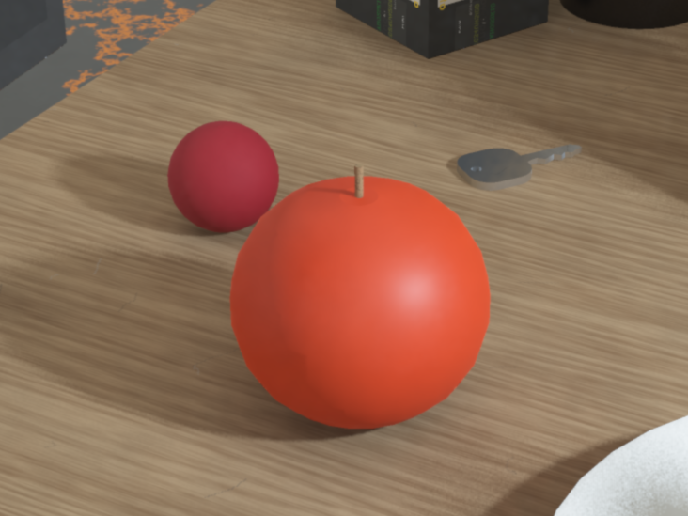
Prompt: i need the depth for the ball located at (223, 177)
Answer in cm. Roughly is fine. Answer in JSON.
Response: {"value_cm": 65}

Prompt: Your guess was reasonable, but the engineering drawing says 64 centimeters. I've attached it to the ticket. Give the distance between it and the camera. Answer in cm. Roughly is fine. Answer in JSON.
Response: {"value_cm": 64}

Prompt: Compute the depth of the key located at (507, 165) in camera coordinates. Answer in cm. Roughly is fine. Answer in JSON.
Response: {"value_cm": 70}

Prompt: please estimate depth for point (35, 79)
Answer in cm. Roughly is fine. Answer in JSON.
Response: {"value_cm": 250}

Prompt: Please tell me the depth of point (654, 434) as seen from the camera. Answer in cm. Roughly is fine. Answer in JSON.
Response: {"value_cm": 52}

